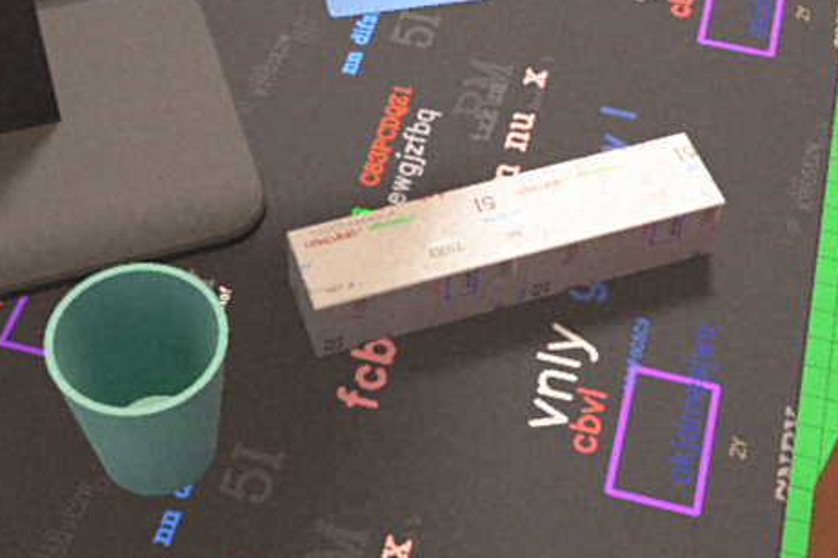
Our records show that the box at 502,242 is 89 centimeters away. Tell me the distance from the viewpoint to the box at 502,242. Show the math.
Distance from the camera = 89.0 cm (your figure)
Answer: 89.0 cm
